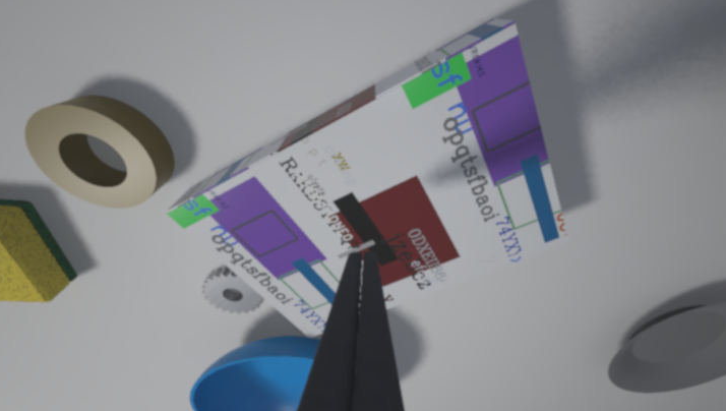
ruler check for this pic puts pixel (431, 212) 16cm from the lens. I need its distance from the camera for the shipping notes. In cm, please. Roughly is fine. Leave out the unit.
16
